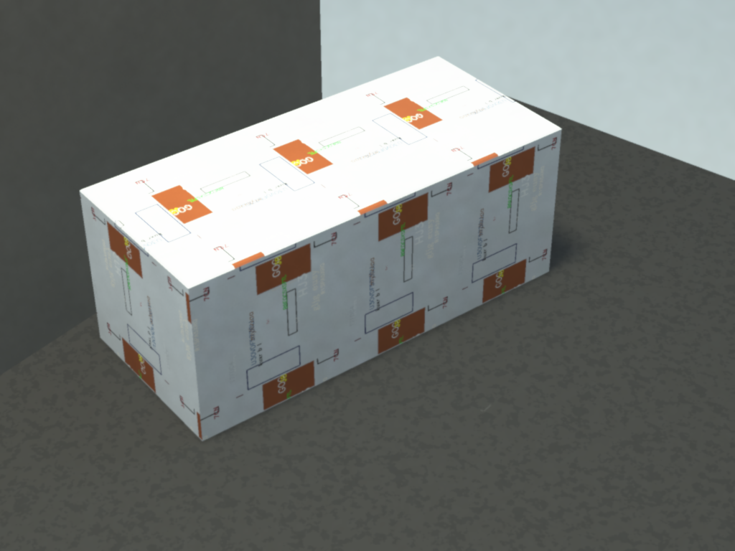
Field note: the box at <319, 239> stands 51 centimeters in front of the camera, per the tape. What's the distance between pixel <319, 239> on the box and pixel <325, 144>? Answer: approx. 5.8 centimeters
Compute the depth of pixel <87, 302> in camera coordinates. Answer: approx. 73.1 centimeters
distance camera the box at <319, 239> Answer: 51 centimeters
